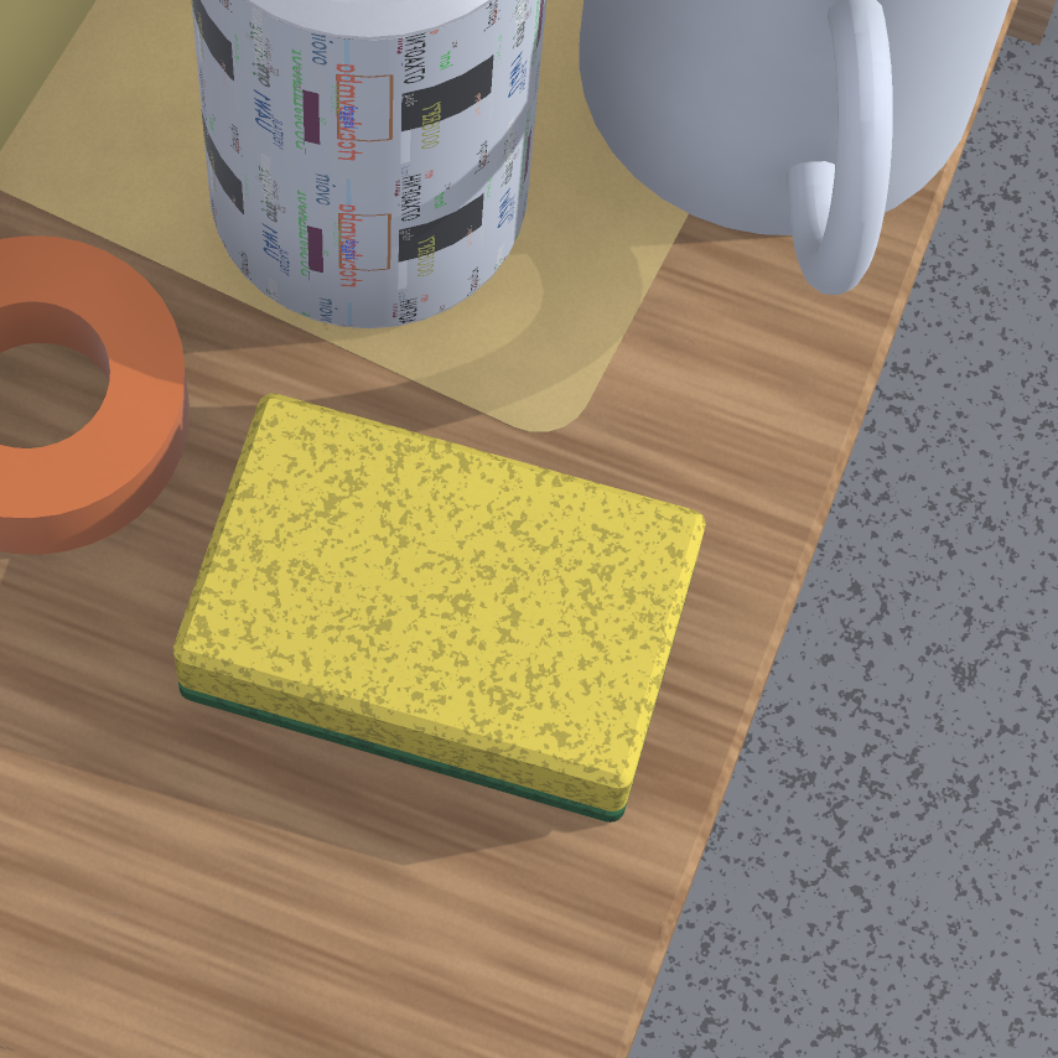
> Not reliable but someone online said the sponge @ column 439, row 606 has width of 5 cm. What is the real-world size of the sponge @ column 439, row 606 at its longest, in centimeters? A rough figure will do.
9
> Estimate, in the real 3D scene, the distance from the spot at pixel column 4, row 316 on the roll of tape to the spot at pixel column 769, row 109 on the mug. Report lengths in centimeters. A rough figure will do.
16
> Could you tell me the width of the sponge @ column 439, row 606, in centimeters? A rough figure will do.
6
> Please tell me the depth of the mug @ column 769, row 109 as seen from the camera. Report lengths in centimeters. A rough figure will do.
63
